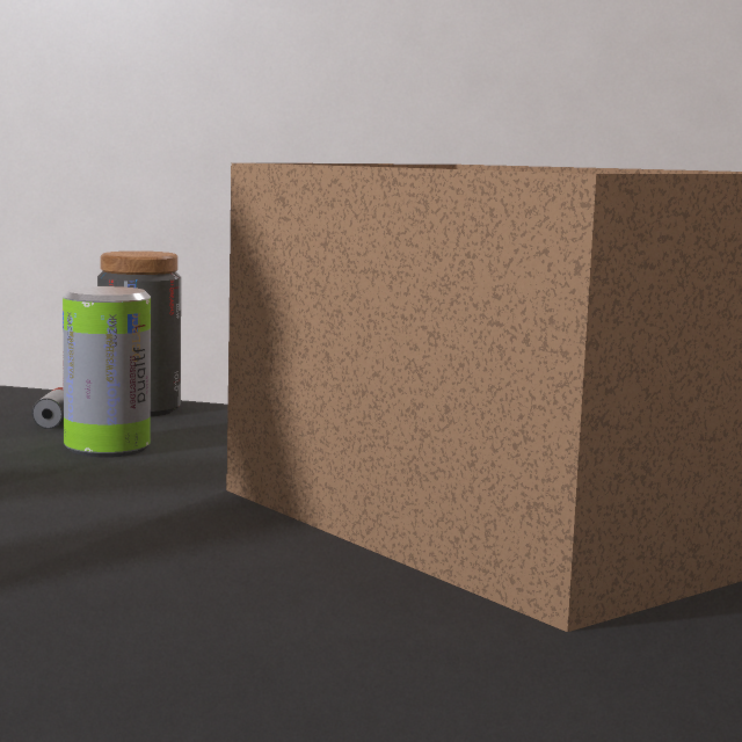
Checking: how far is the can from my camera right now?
The depth is 92.7 centimeters.
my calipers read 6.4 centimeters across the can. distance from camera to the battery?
103.2 centimeters from the camera.
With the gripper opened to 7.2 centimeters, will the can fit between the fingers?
Yes
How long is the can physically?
12.6 centimeters end to end.
